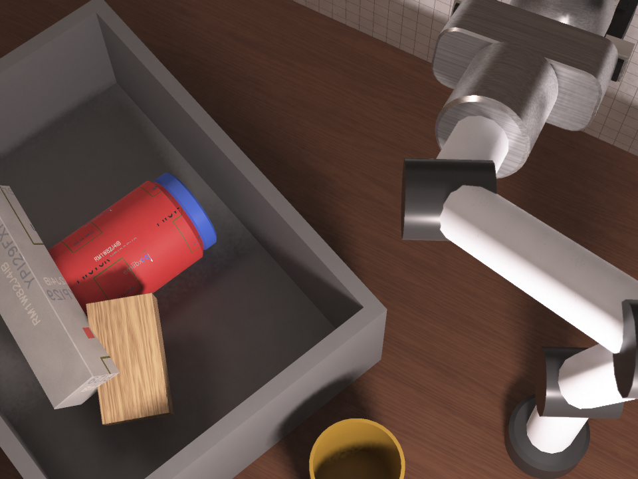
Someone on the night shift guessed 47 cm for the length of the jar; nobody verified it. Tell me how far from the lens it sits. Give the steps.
Actual span ≈ 13.2 cm
Edge pixels: (72, 291), (198, 202)
Span in pixels = sqrt((198 - 72)^2 + (291 - 202)^2) = 154 px
Focal length ≈ 1190 px
Distance = focal length * actual span / span in pixels = 1190 * 13.2 / 154 = 102.0 cm
